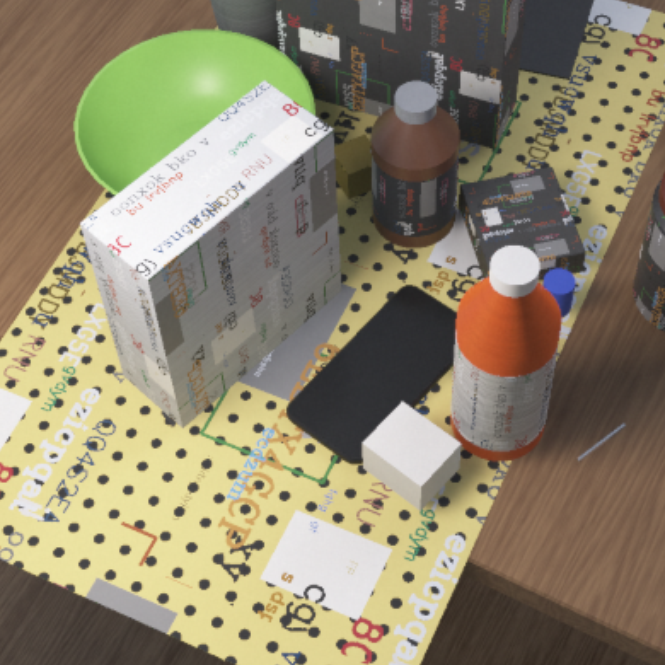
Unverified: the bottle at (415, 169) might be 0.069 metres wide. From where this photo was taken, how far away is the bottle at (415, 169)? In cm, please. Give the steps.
Real size ≈ 6.2 cm
Edge pixels: (372, 164), (457, 164)
Size in pixels = 457 - 372 = 85 px
Focal length ≈ 1510 px
Depth = focal length * real size / size in pixels = 1510 * 6.2 / 85 = 110.1 cm
